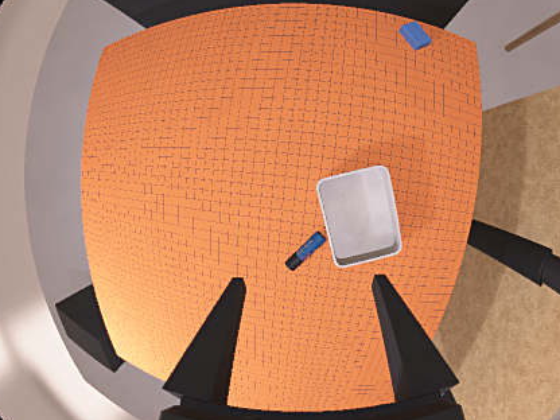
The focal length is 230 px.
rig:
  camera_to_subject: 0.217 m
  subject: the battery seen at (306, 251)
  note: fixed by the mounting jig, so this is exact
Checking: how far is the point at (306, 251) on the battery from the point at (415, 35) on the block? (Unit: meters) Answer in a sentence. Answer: The segment joining the point at (306, 251) on the battery and the point at (415, 35) on the block has a length of 0.257 m.
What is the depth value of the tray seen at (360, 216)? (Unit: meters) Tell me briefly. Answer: The depth of the tray seen at (360, 216) is 0.213 m.
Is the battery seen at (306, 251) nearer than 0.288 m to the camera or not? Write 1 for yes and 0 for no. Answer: 1
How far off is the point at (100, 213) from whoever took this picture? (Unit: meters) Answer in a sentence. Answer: The distance between the lens and the point at (100, 213) is 0.285 m.
